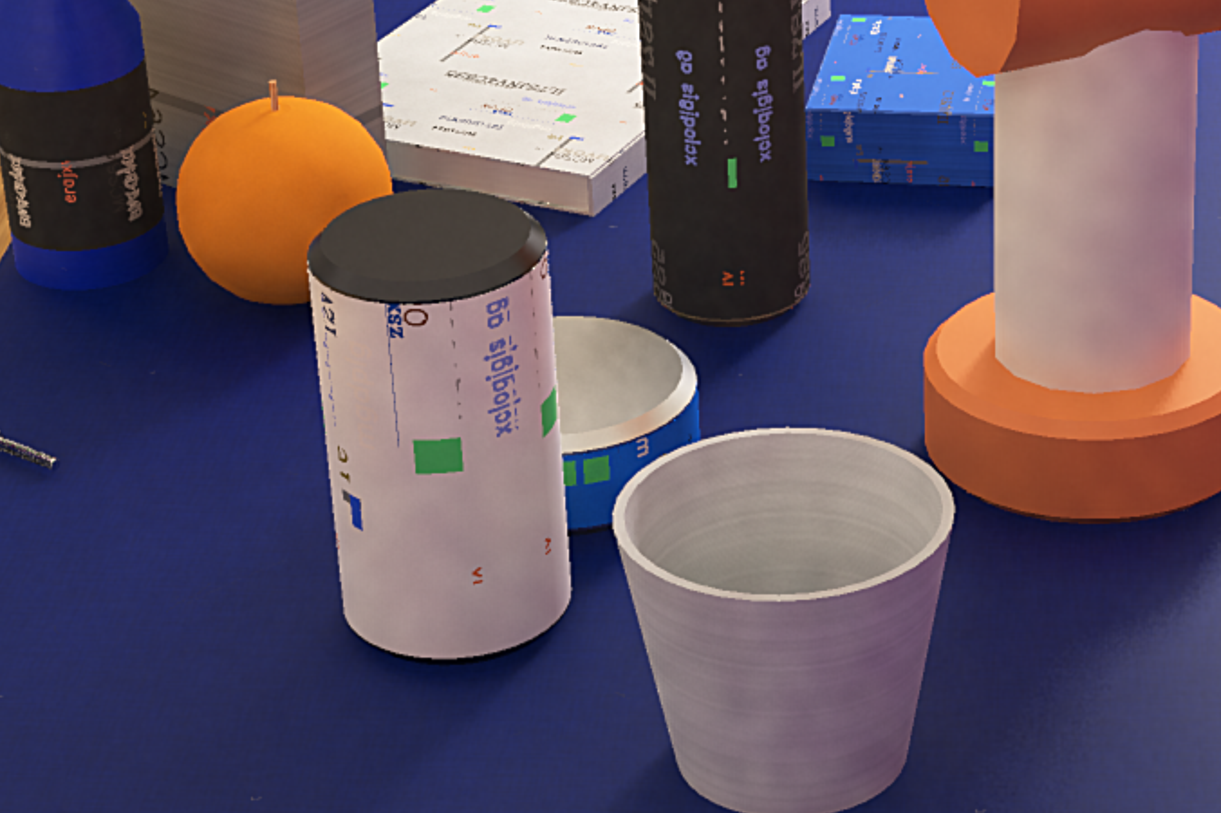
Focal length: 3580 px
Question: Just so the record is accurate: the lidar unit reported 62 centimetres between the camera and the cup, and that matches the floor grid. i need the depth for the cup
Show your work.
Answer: Depth ~ 62.0 cm (from the question)
There's nothing to calculate: the depth is 62.0 cm.
